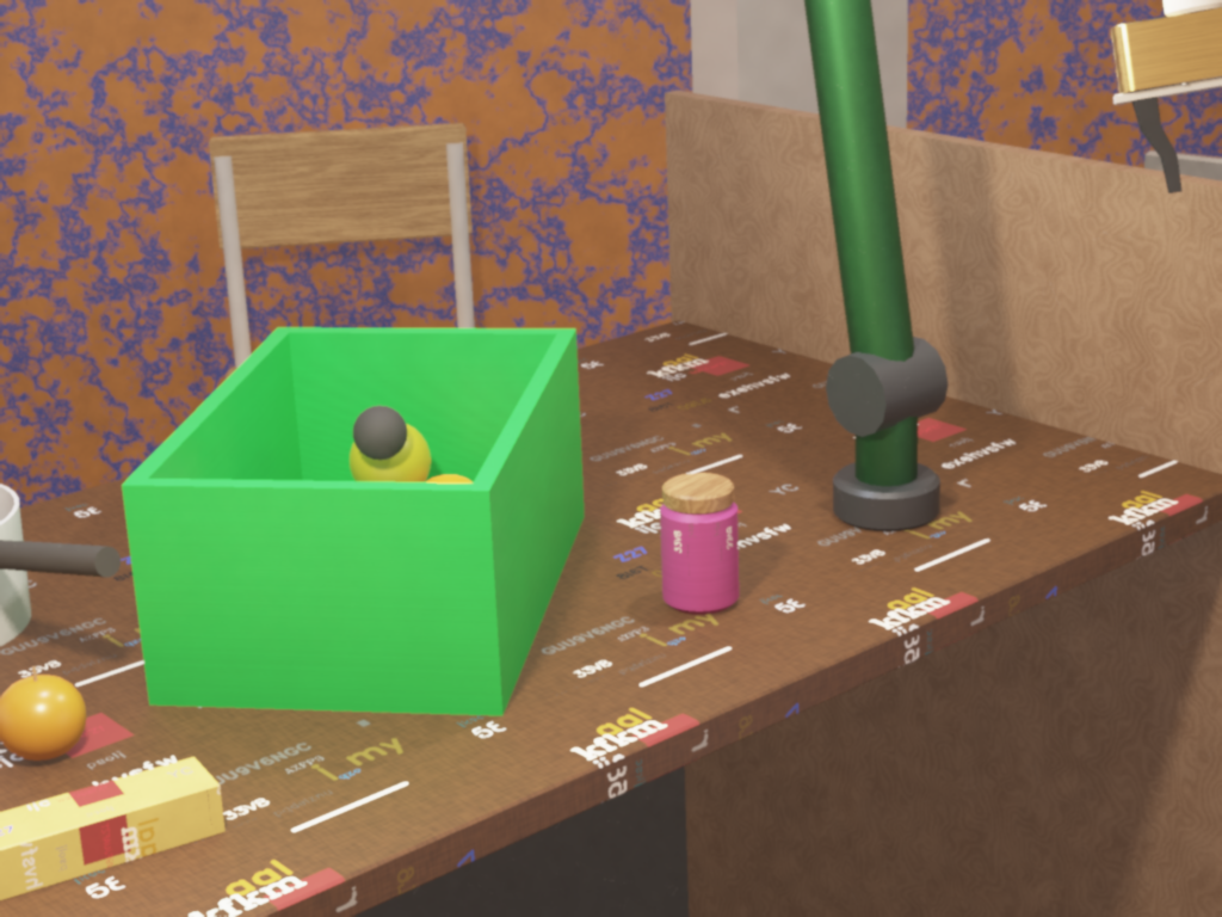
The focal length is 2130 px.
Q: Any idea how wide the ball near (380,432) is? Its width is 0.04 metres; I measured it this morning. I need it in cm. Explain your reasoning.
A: Physical size = 4.0 cm (from the question)
So the width is 4.0 cm.
